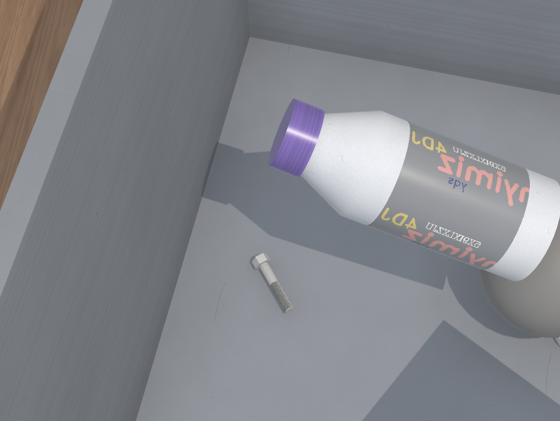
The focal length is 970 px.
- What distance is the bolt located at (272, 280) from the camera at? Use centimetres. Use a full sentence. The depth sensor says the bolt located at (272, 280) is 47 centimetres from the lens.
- The bolt located at (272, 280) has a depth from the camera of 47 centimetres.
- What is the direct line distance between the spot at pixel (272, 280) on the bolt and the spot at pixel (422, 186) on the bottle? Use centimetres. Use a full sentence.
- In the real scene, the spot at pixel (272, 280) on the bolt and the spot at pixel (422, 186) on the bottle are separated by 12.2 centimetres, point to point.
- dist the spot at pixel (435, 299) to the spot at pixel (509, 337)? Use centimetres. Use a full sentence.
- The direct distance between the spot at pixel (435, 299) and the spot at pixel (509, 337) works out to 3.9 centimetres.
